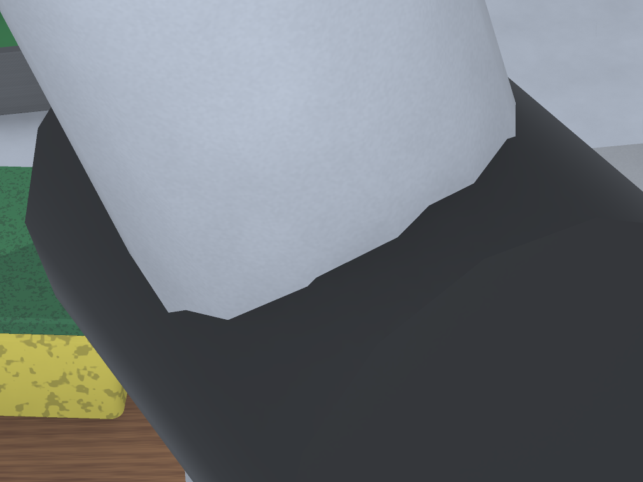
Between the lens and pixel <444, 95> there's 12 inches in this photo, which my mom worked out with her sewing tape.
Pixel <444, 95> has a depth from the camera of 12 inches.
